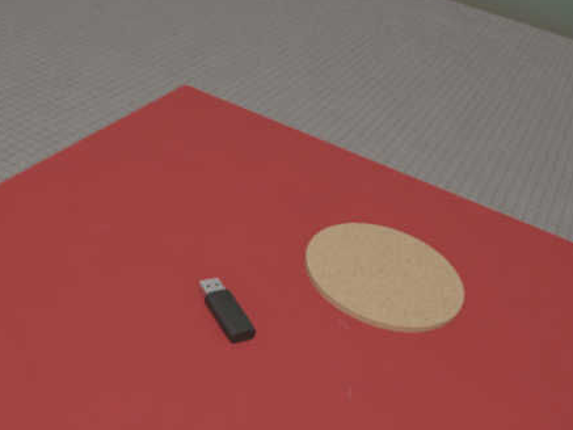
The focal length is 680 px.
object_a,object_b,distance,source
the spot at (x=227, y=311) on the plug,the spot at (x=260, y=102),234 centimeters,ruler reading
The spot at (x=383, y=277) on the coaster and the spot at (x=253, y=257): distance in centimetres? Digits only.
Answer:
8.2
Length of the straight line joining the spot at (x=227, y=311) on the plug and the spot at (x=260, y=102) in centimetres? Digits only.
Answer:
234
